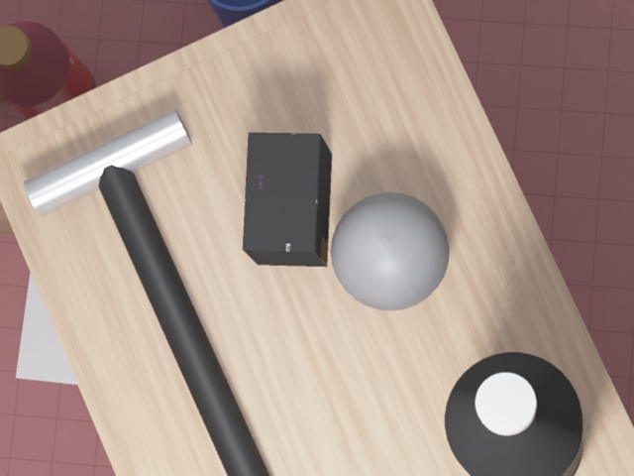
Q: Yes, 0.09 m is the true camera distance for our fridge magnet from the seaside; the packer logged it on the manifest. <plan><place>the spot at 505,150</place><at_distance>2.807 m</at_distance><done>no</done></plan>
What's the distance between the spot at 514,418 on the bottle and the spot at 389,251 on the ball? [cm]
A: That's roughly 27 cm.
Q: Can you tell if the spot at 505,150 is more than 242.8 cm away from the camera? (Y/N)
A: N.
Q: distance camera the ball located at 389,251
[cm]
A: Around 135.1 cm.
